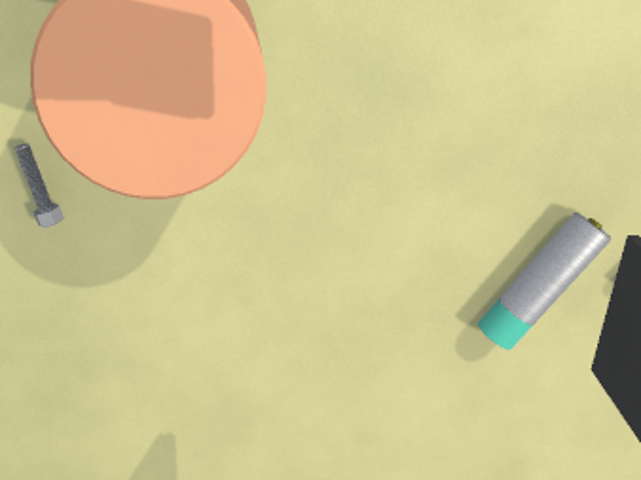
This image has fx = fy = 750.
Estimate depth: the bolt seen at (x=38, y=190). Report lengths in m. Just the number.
0.23
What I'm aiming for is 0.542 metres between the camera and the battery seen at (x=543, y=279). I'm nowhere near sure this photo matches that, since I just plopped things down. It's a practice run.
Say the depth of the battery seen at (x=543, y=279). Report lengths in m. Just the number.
0.255
